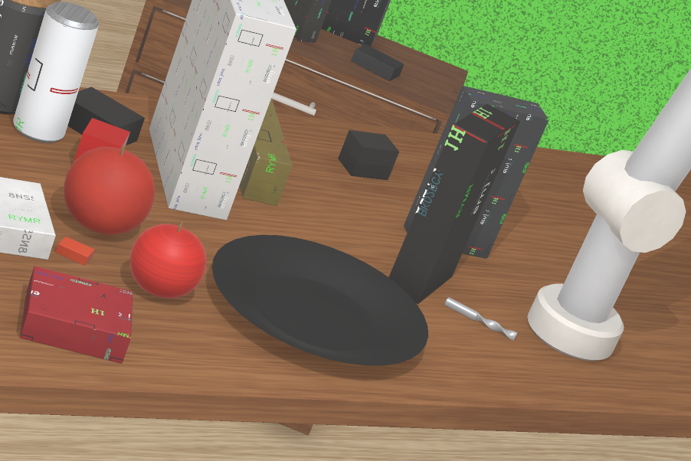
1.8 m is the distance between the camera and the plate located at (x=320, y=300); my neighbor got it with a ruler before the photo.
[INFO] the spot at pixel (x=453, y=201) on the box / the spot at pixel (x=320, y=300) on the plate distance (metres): 0.17
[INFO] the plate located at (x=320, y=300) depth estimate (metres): 1.8
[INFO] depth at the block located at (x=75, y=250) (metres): 1.7
